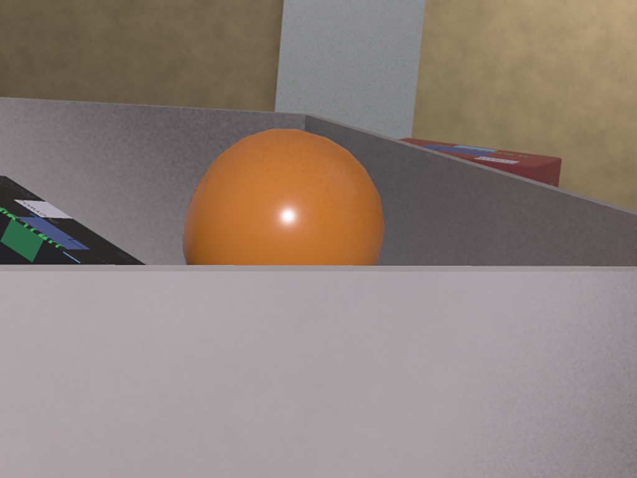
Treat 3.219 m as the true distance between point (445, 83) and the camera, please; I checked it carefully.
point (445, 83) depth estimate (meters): 3.219
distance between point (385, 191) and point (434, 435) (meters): 0.277
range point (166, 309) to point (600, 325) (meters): 0.107
